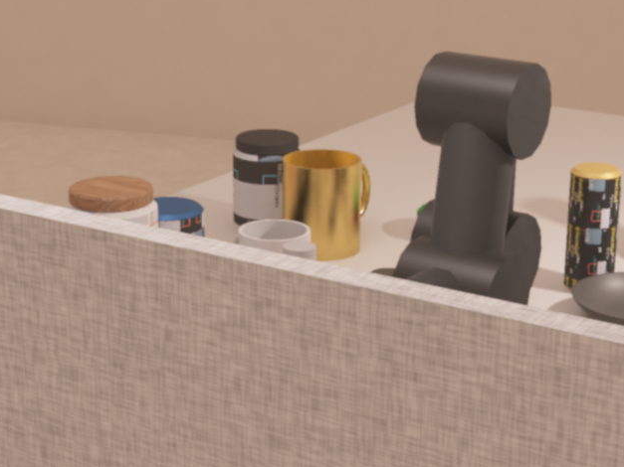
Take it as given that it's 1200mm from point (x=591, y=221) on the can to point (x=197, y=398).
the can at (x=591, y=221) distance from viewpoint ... 2213mm.
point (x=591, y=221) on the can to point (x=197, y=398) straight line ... 1200mm.
